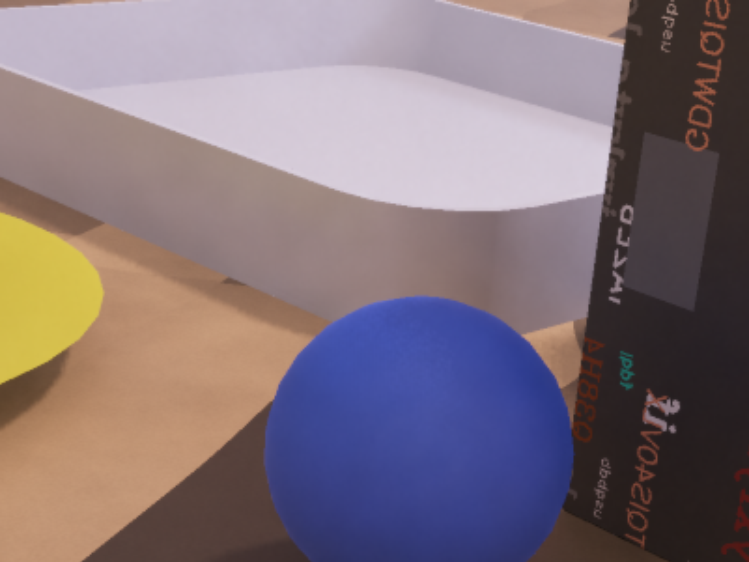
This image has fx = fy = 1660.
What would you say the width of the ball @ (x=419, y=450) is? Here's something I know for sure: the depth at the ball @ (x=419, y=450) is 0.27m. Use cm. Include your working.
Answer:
Distance = 27.0 cm (as stated)
Opposite edges: (310, 342), (527, 559)
Apparent size = sqrt((527 - 310)^2 + (559 - 342)^2) = 307 px
Physical size = distance * apparent size / focal length = 27.0 * 307 / 1660 = 5.0 cm
